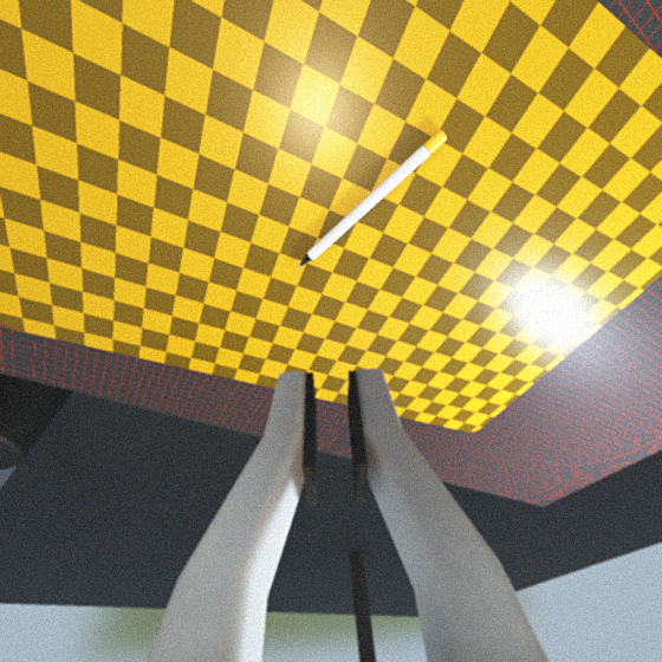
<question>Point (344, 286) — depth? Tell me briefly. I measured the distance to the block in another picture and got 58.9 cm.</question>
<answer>27.7 cm or so.</answer>
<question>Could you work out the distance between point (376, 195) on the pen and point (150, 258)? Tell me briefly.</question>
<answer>Somewhere around 18 cm.</answer>
